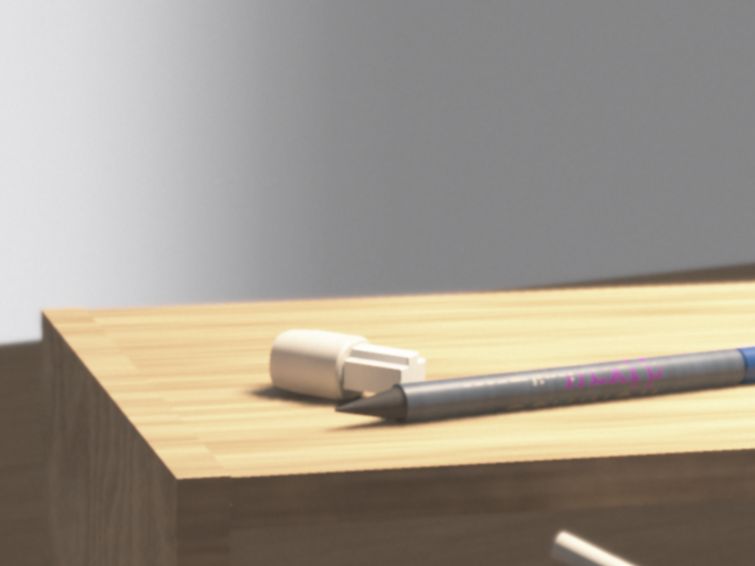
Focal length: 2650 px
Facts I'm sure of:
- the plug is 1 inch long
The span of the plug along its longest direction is 1 inch.
